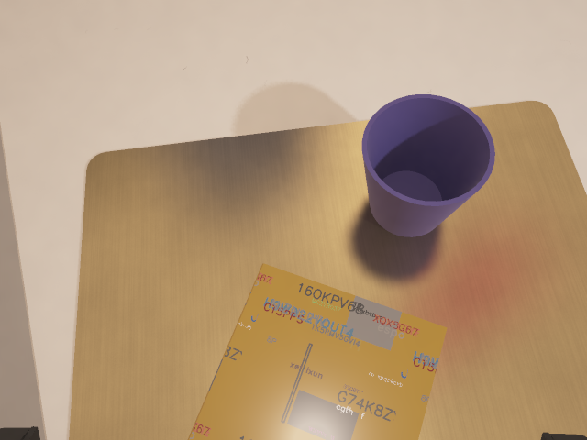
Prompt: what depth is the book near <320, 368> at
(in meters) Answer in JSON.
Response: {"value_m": 0.307}

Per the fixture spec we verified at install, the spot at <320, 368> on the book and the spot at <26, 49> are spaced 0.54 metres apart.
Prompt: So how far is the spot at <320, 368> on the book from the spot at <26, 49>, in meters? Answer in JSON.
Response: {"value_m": 0.54}

